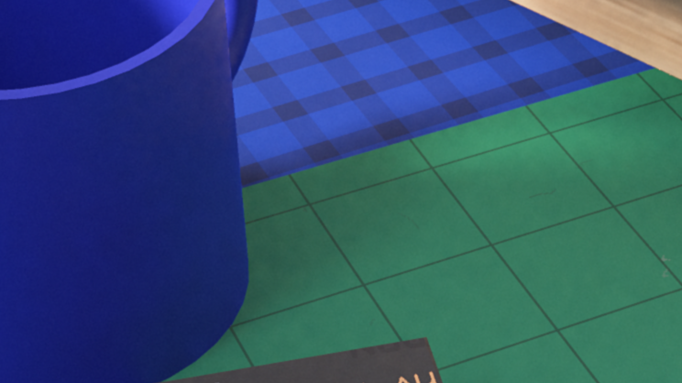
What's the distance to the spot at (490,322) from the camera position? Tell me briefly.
In camera coordinates, the spot at (490,322) has a depth of 16.9 inches.
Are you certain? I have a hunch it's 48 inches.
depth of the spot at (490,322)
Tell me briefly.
The spot at (490,322) is at a depth of 16.9 inches.
